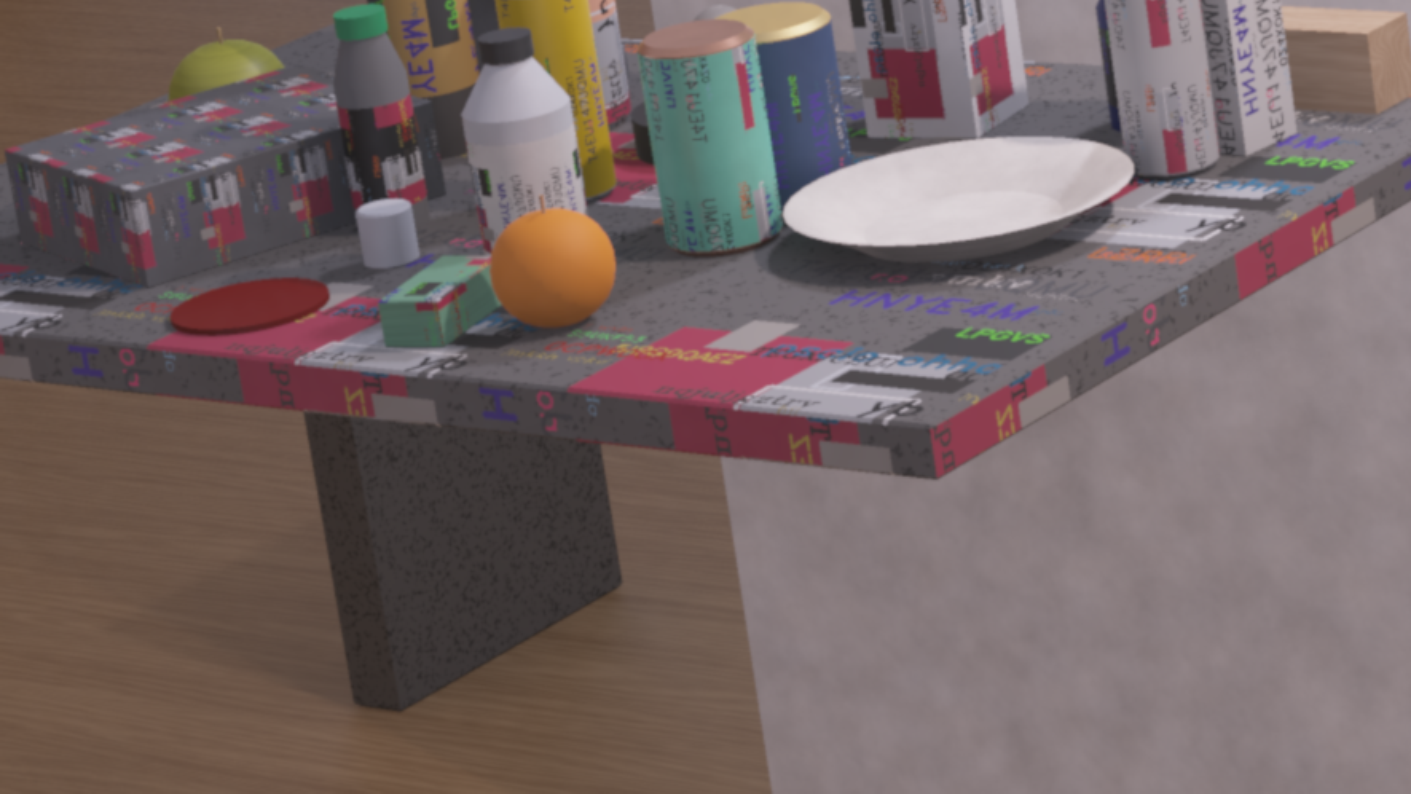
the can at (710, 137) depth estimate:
3.16 m
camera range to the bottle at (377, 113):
3.3 m
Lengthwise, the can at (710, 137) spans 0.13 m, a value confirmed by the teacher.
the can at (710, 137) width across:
0.06 m
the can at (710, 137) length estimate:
0.13 m
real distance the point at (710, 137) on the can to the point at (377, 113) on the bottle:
0.24 m
